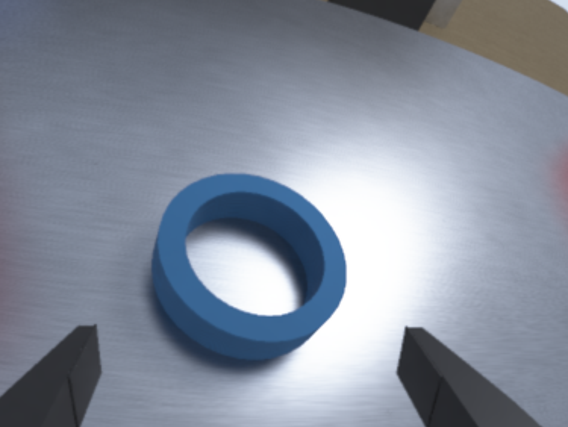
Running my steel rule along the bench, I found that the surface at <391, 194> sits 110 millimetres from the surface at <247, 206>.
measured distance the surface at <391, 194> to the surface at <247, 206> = 110 millimetres.
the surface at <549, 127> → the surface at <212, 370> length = 476 millimetres.
